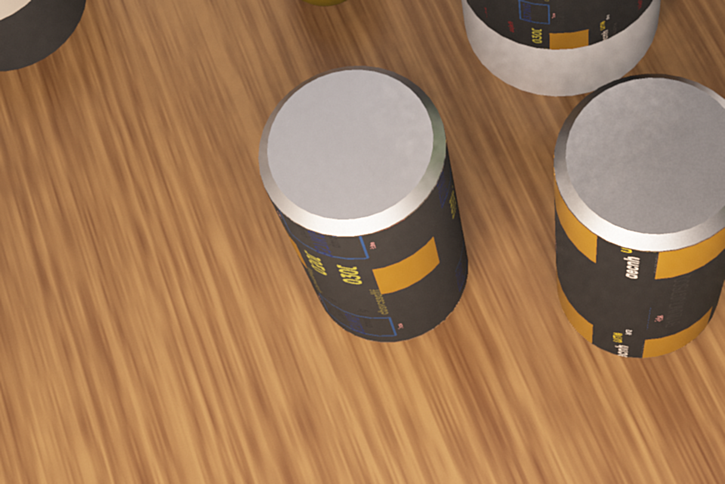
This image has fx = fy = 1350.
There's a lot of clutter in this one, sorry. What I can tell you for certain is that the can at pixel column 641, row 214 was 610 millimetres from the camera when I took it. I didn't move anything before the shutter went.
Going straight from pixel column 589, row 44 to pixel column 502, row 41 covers 51 millimetres.
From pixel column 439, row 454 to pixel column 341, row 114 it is 212 millimetres.
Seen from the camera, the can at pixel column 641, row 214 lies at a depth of 610 millimetres.
